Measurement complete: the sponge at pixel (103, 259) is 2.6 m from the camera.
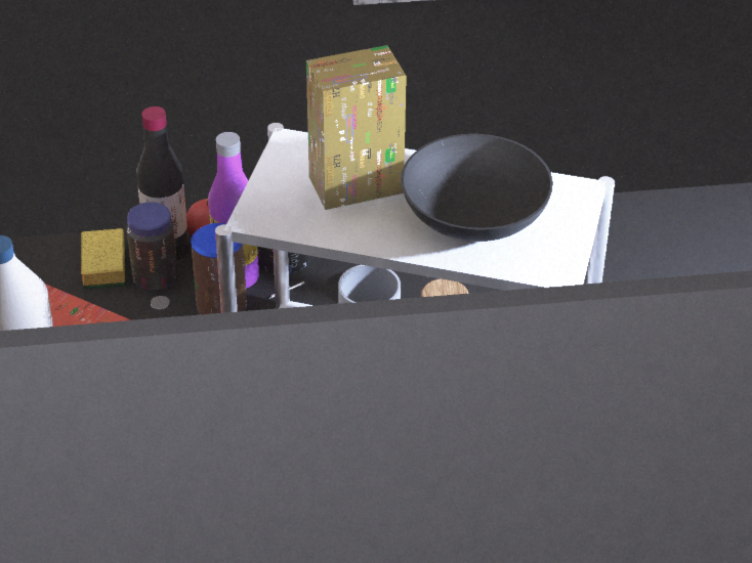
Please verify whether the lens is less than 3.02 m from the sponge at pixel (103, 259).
Yes
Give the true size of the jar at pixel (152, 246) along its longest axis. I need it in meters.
0.14 m.
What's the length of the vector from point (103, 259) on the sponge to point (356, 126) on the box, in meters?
Straight line: 0.64 m.
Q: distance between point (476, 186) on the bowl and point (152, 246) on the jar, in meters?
It comes to 0.57 m.
